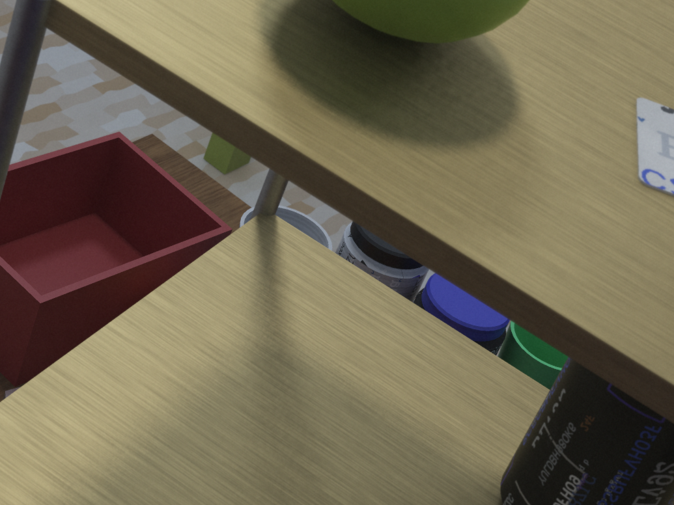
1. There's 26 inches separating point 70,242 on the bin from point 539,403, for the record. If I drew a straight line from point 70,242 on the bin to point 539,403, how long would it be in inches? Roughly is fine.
26
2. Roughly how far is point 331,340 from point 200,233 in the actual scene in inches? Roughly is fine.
23
